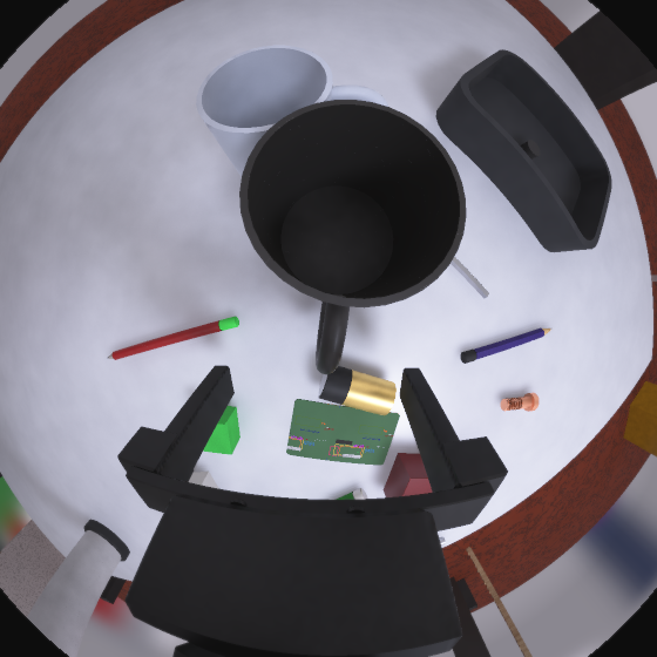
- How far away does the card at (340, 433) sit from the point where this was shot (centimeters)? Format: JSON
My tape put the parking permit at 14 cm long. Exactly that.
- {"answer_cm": 19.9}
